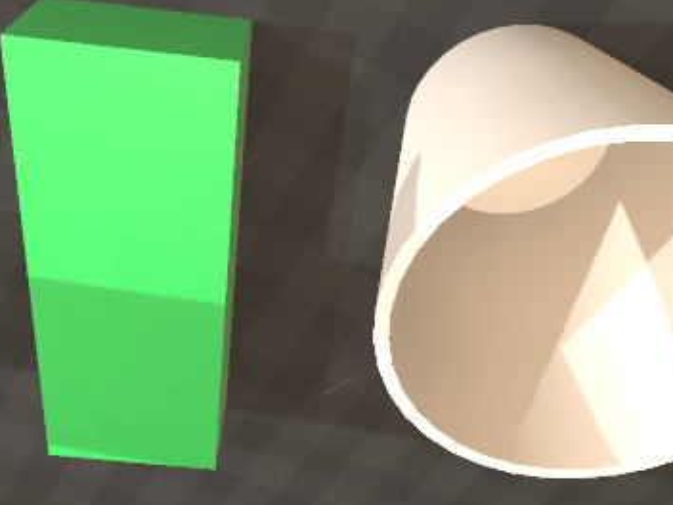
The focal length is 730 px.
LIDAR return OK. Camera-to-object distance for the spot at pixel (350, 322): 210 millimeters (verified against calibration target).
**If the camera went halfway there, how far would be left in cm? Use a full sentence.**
Going by the figure you gave, it's 10.5 cm.

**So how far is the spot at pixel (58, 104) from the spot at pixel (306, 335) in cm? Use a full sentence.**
As the crow flies, the spot at pixel (58, 104) to the spot at pixel (306, 335) is 10 cm.

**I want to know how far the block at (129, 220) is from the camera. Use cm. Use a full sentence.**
The camera sees the block at (129, 220) at a depth of 16 cm.

